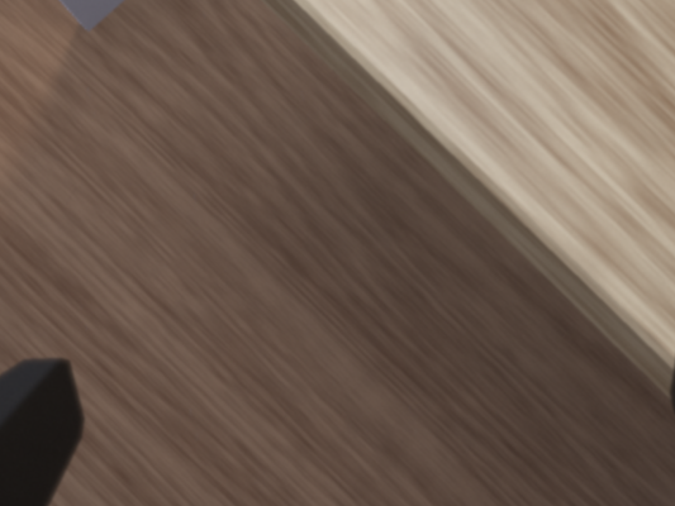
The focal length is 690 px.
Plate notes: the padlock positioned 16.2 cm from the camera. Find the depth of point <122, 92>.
110.1 cm.
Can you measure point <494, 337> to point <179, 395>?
47.8 cm.
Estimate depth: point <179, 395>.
104.7 cm.
